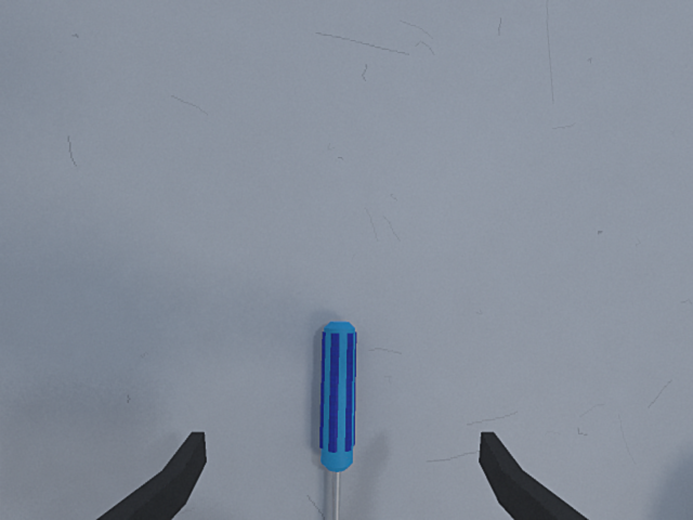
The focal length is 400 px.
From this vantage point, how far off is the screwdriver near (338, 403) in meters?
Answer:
0.185 m.
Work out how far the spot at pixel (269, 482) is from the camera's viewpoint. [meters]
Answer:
0.193 m.
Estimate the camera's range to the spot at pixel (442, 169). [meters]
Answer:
0.22 m.
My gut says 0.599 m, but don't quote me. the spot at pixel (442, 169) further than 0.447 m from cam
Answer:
Nope.
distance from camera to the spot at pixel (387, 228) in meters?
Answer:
0.213 m.
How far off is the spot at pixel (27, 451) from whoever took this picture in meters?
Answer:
0.18 m.
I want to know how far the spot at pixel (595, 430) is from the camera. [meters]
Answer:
0.218 m.
